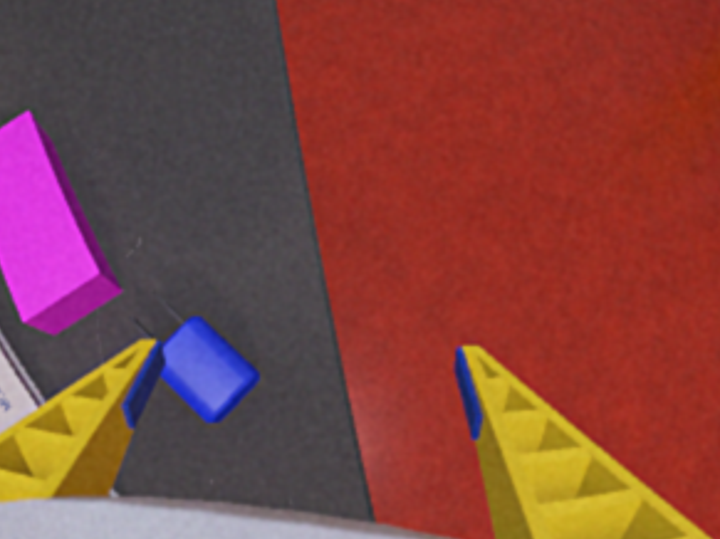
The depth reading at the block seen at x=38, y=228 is 169mm.
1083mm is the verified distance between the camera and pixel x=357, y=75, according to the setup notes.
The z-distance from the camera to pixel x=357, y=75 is 1083mm.
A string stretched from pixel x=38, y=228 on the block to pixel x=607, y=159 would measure 1145mm.
